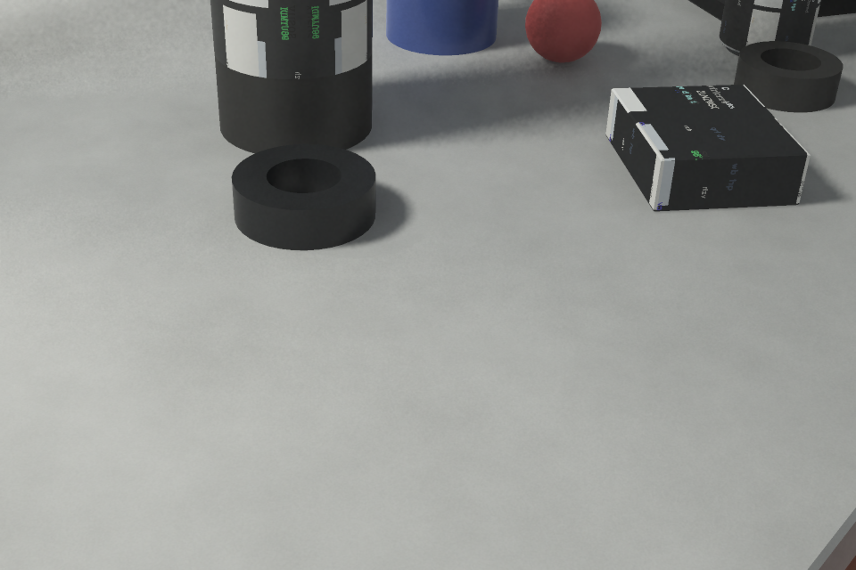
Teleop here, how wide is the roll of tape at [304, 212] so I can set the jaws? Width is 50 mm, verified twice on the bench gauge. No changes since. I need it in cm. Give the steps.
True span ≈ 5.0 cm (as stated)
No estimate is needed, so the answer is 5.0 cm.
